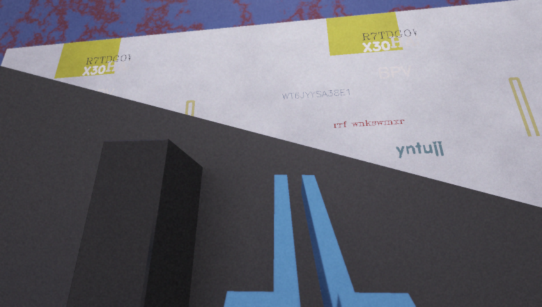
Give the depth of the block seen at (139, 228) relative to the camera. 0.14 metres from the camera.
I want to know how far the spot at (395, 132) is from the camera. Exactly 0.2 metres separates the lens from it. It's 0.2 metres away.
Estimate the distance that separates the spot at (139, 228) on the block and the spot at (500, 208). I get 0.214 metres.
